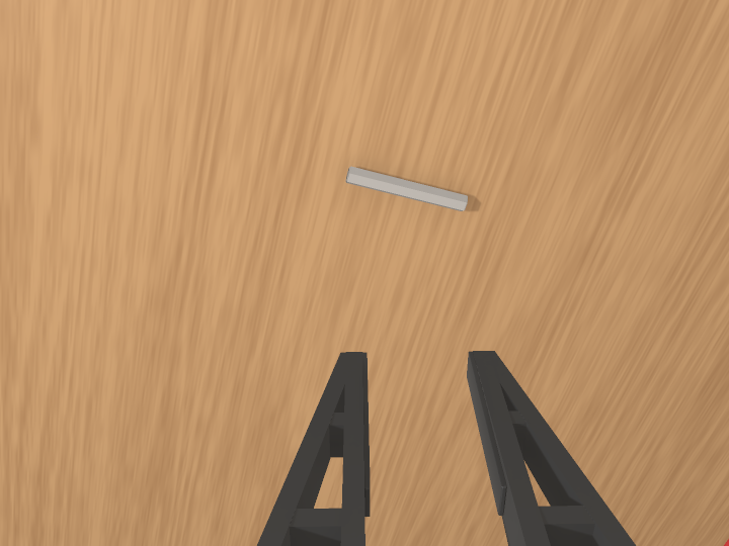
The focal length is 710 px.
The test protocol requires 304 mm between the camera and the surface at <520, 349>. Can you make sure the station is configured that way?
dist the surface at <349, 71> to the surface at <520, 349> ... 121 mm
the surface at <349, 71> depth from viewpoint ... 212 mm
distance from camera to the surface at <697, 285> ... 251 mm
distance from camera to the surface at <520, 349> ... 264 mm
